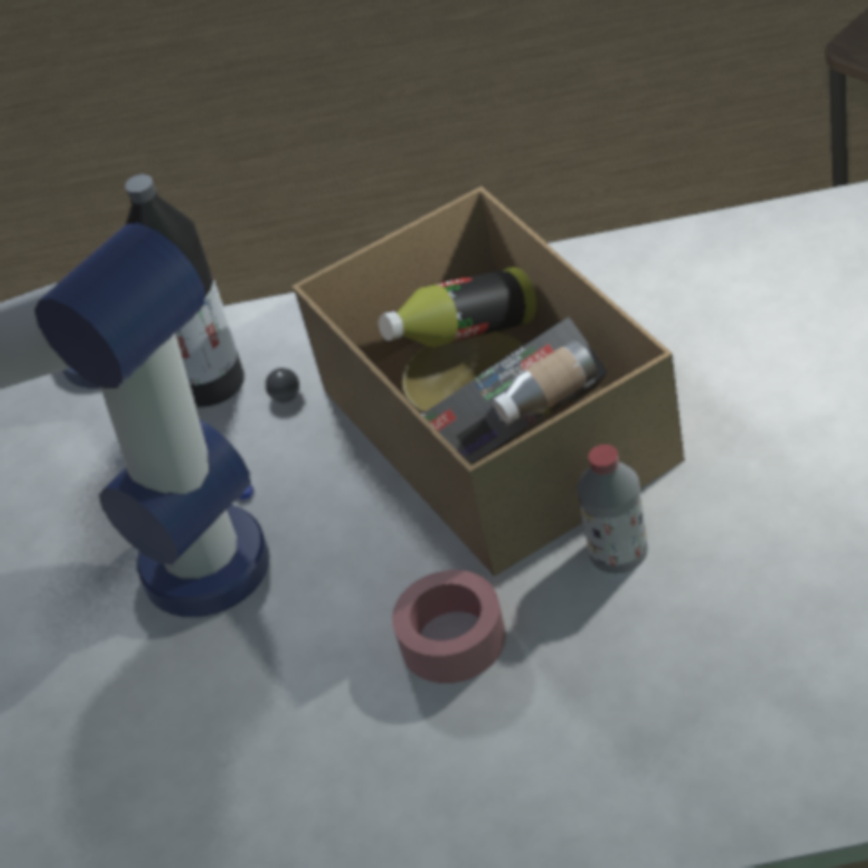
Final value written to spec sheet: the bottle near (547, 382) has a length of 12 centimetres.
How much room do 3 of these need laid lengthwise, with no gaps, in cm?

36 centimetres

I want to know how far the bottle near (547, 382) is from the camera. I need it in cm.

216 centimetres

